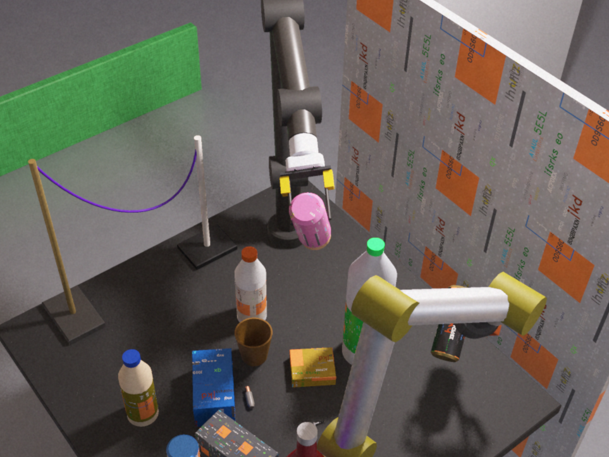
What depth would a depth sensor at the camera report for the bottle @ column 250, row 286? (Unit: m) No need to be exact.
approximately 1.7 metres

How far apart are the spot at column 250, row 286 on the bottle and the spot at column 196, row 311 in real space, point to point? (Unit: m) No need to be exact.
approximately 0.2 metres

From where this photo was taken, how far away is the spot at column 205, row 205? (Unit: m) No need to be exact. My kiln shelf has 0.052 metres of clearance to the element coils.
approximately 1.8 metres

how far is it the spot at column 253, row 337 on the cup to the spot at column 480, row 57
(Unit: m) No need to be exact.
approximately 0.7 metres

